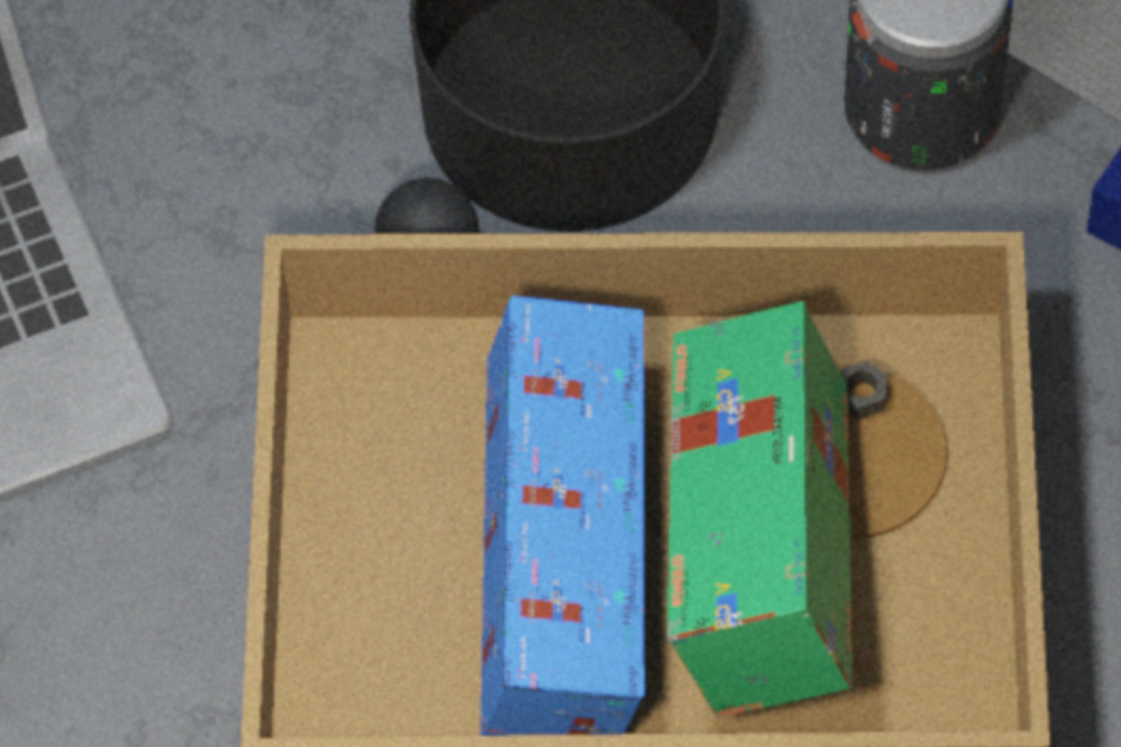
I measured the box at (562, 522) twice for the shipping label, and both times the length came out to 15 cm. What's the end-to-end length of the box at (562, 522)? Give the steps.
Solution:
Actual size = 15.0 cm (your figure)
There's nothing to calculate: the length is 15.0 cm.
